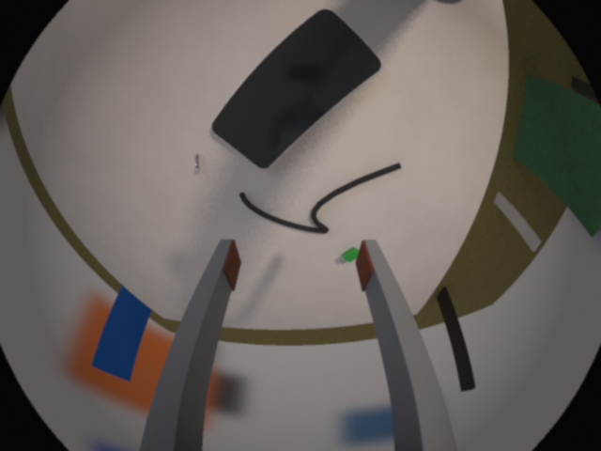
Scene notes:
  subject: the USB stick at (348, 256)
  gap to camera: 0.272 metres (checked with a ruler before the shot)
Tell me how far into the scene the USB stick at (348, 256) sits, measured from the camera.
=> 0.272 metres
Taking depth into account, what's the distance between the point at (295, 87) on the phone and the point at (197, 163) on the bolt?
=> 0.124 metres
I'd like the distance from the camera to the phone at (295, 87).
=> 0.137 metres
